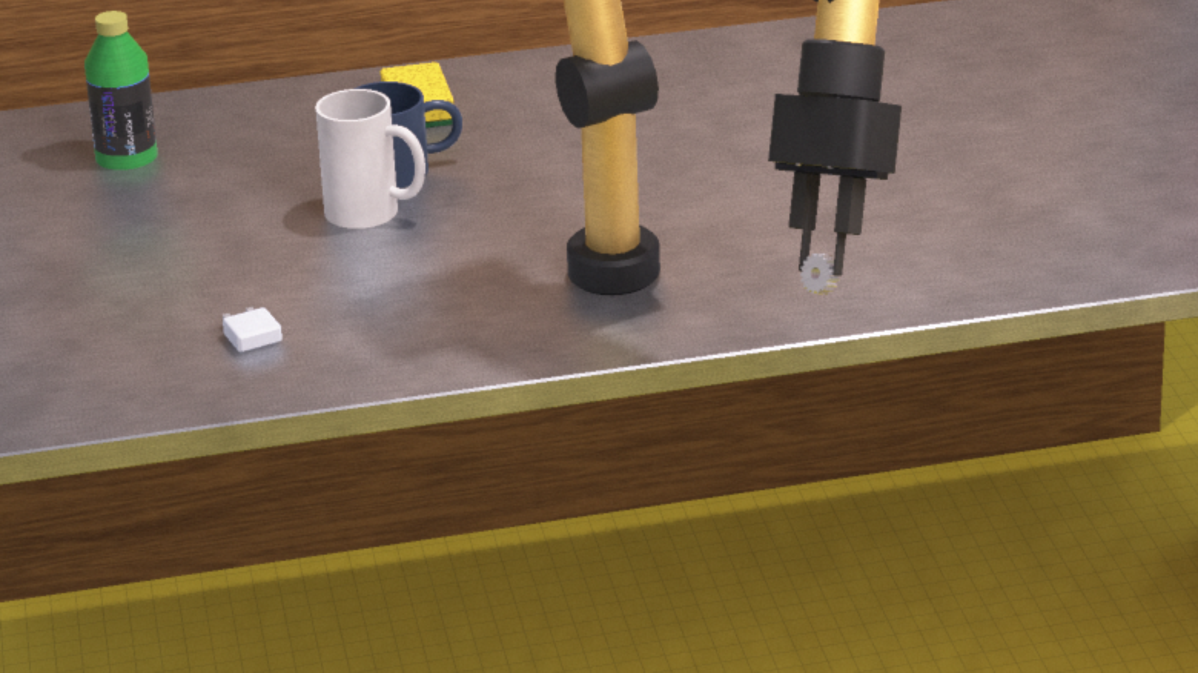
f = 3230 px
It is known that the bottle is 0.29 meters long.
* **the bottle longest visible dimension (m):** 0.29
